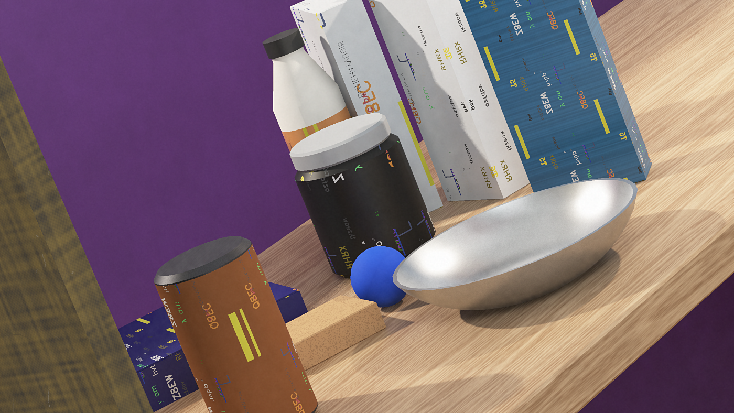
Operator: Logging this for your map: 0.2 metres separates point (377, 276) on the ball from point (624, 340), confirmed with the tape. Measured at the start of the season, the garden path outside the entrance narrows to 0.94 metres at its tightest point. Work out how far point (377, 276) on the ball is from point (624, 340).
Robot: 0.2 metres
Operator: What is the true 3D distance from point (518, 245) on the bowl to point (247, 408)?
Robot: 0.22 metres
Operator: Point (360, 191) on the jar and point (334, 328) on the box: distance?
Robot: It comes to 0.13 metres.
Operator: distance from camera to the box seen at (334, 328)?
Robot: 1.42 metres from the camera.
